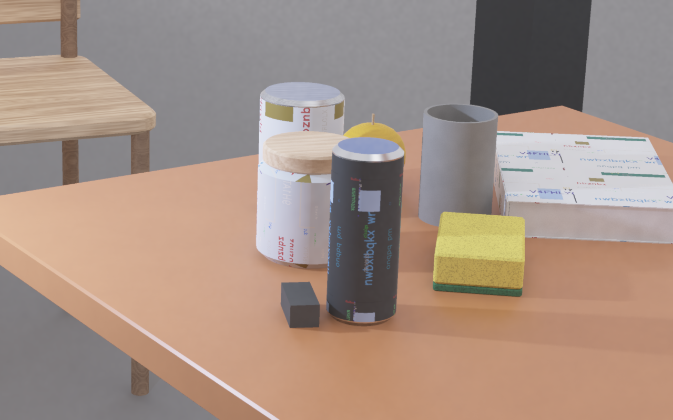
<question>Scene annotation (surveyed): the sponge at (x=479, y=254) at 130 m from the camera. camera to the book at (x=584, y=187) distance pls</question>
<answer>~152 centimeters</answer>
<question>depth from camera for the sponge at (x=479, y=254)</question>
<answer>About 134 centimeters, going by the photo. Is 130 m a typo?</answer>
